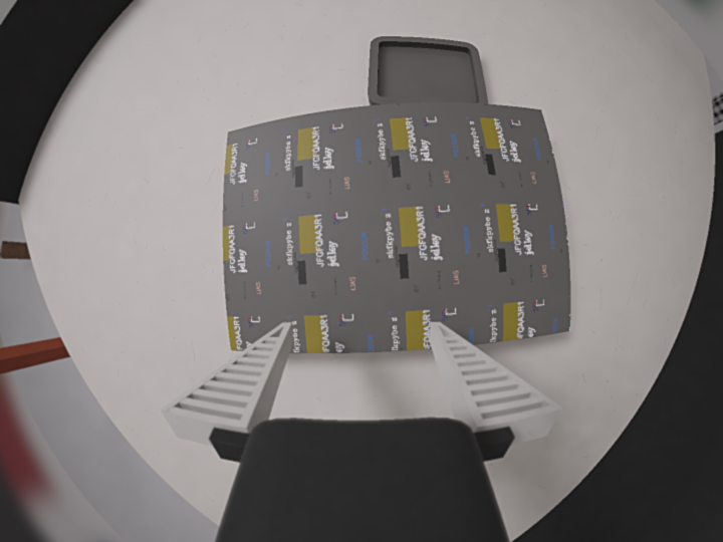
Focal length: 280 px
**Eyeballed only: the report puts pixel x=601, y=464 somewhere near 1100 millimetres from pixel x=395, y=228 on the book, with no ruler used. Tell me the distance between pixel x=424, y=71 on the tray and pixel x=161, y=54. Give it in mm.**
In the real scene, pixel x=424, y=71 on the tray and pixel x=161, y=54 are separated by 329 millimetres, point to point.

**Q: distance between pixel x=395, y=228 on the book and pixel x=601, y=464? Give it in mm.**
Measured in 3D, the distance from pixel x=395, y=228 on the book to pixel x=601, y=464 is 529 millimetres.

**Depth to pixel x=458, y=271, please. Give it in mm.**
In camera coordinates, pixel x=458, y=271 has a depth of 158 millimetres.

